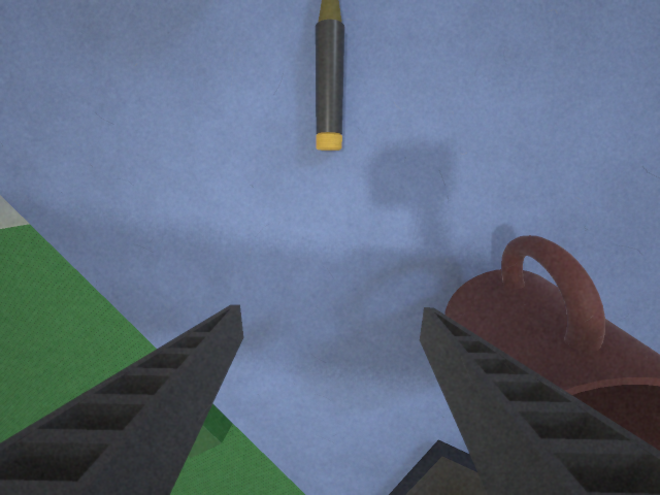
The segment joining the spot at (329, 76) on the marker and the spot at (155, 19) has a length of 11.9 centimetres.
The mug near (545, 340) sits 10.4 centimetres from the camera.
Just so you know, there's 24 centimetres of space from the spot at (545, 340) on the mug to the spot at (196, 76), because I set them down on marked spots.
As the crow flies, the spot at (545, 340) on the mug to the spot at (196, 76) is 24 centimetres.
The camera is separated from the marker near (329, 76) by 13.4 centimetres.
